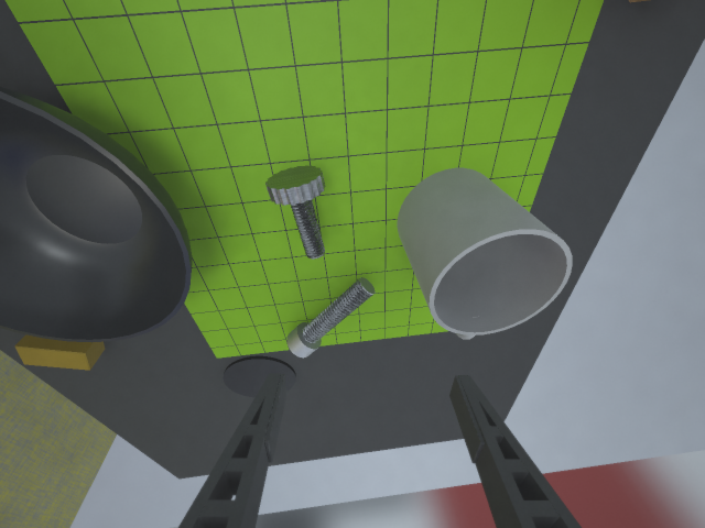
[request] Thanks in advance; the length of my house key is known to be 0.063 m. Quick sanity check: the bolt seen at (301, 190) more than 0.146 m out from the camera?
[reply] Yes
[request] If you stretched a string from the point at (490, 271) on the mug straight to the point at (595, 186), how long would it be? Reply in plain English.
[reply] About 0.117 m, straight-line.
